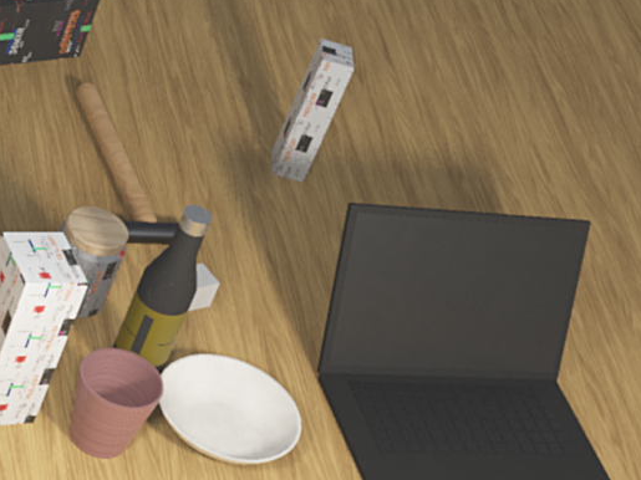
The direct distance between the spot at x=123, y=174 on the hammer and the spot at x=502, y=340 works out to 1.6 feet.
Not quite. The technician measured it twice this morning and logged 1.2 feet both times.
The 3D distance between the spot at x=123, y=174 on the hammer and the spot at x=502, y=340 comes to 1.2 feet.
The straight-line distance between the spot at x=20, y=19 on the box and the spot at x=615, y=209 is 2.1 feet.
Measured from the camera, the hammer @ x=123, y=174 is 6.5 feet away.
